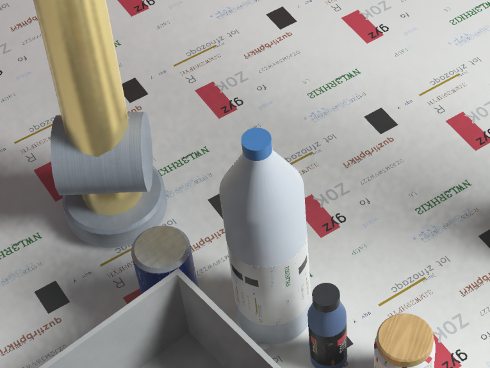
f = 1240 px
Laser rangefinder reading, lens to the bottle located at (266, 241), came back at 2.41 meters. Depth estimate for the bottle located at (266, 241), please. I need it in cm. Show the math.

Depth = 241.0 cm (your figure)
No estimate is needed, so the answer is 241.0 cm.
